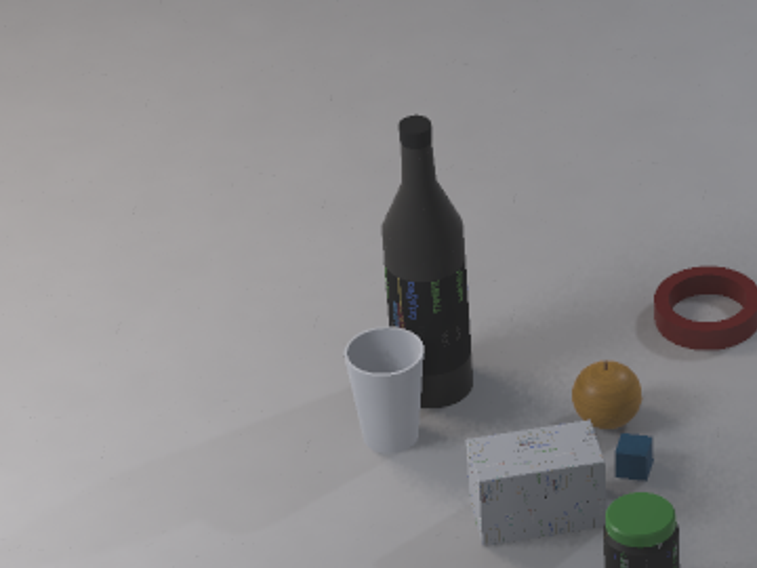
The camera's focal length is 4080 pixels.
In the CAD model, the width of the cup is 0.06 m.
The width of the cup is 0.06 m.
